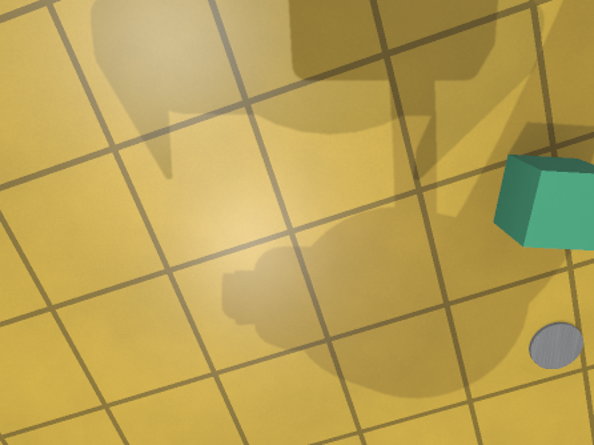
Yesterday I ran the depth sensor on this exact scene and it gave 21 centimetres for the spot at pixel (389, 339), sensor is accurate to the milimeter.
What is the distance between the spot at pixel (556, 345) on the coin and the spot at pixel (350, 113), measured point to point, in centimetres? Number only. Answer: 12.2
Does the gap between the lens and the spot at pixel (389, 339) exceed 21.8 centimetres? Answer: no
